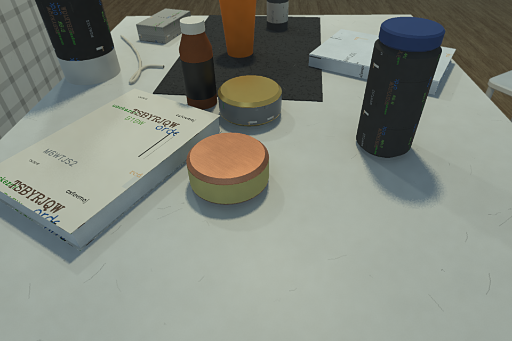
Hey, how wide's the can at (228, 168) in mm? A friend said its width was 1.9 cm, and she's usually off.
80
